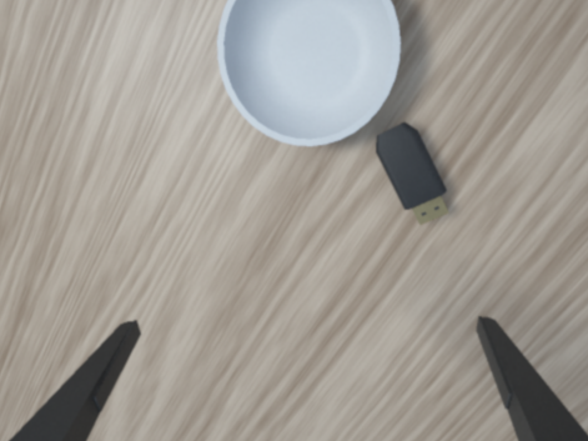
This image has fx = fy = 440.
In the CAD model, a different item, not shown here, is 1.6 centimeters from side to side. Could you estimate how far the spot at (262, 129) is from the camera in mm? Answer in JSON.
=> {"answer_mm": 196}
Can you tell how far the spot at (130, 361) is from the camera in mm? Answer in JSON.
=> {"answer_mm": 281}
